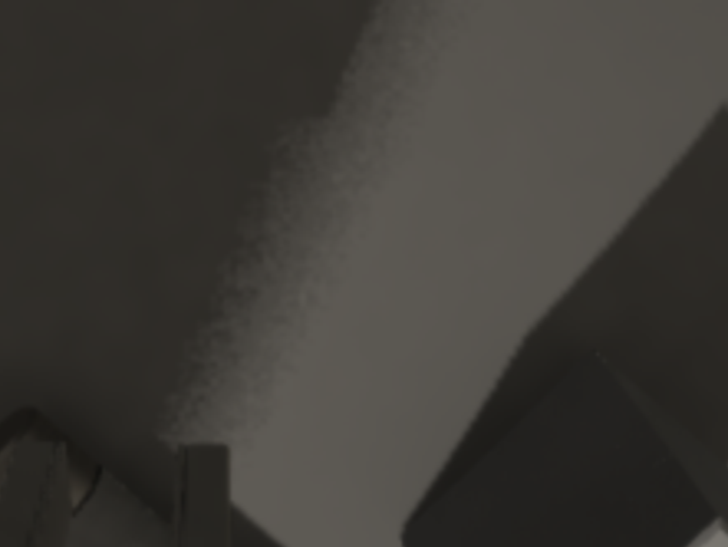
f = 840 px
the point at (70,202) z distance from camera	11.2 cm
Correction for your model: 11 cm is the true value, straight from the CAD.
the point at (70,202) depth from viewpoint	11 cm
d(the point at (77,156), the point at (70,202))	0.7 cm
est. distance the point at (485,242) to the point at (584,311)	2.1 cm
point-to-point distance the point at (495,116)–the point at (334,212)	2.6 cm
